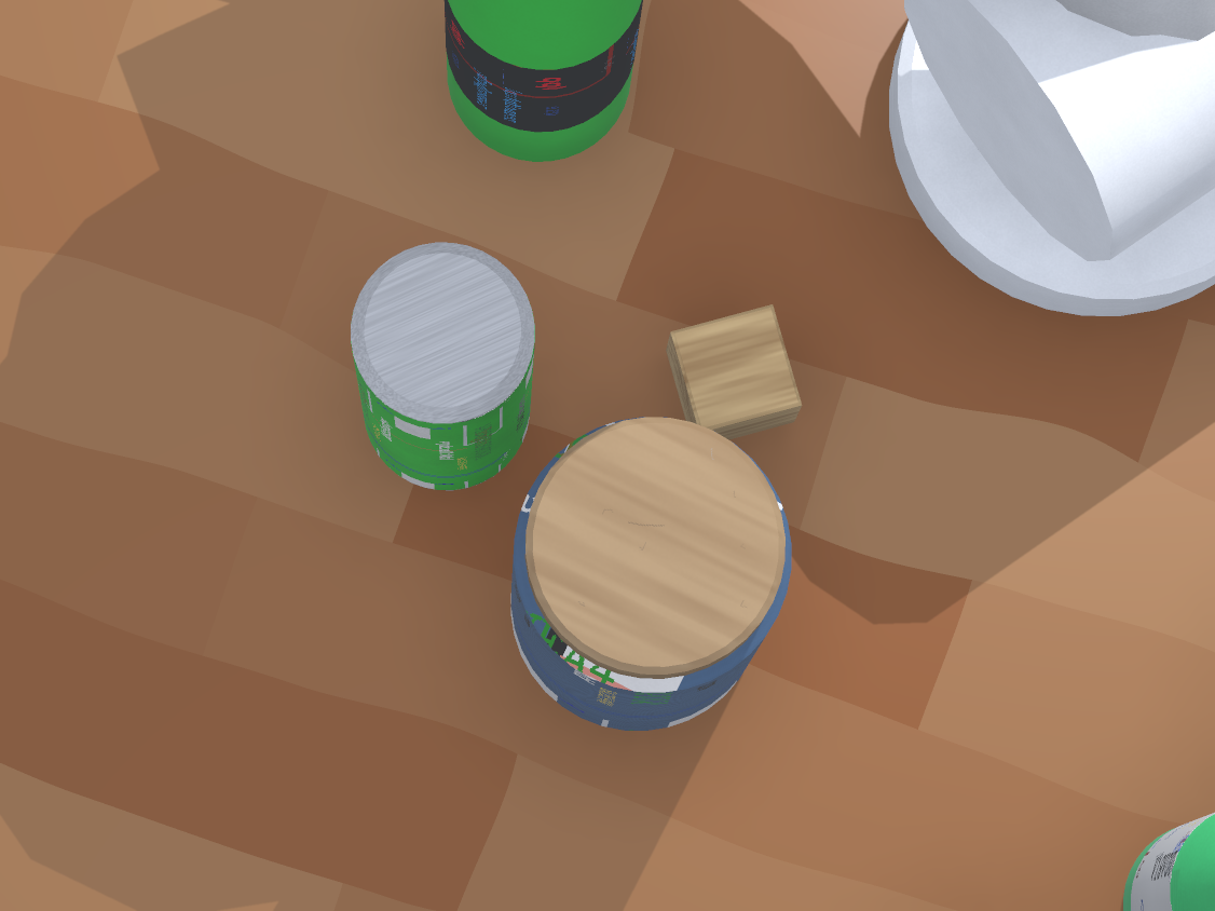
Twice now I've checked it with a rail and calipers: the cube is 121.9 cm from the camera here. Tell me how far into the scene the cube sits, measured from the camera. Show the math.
Distance: about 121.9 cm (given)
No estimate is needed, so the answer is 121.9 cm.
